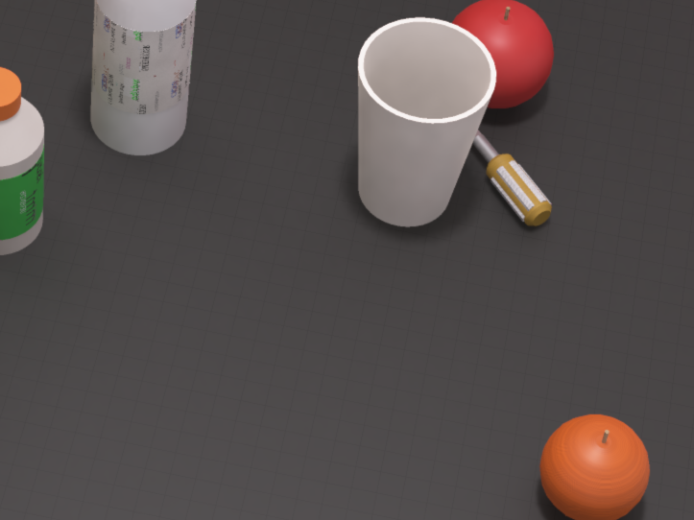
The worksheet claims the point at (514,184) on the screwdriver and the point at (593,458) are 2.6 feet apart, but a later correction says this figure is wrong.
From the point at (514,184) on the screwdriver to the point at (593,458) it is 0.7 feet.
